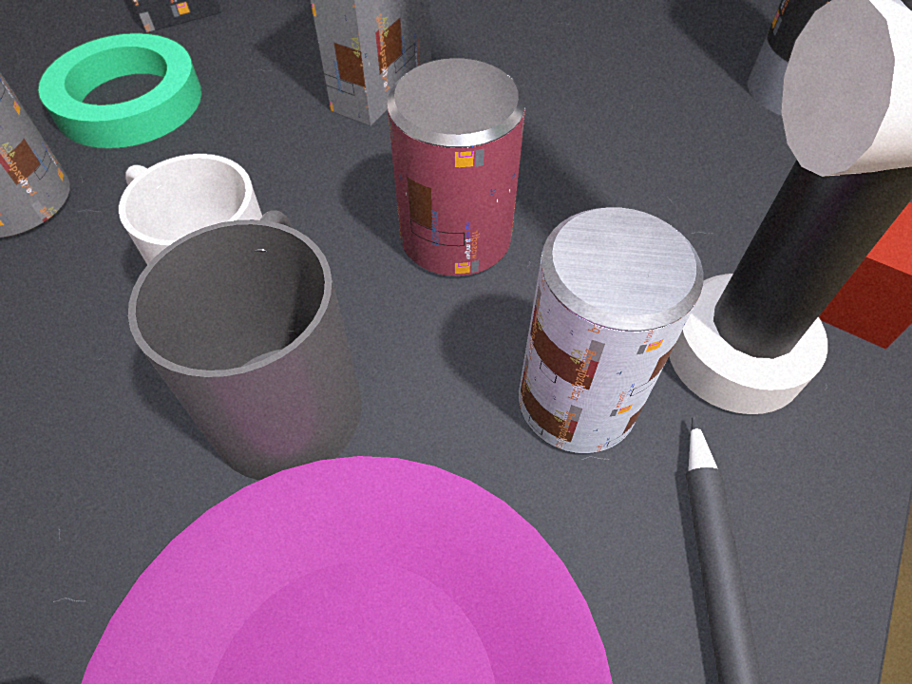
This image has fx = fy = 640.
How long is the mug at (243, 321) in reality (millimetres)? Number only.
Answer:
122
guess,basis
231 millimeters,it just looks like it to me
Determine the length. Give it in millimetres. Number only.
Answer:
122
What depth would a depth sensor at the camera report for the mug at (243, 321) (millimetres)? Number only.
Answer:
347
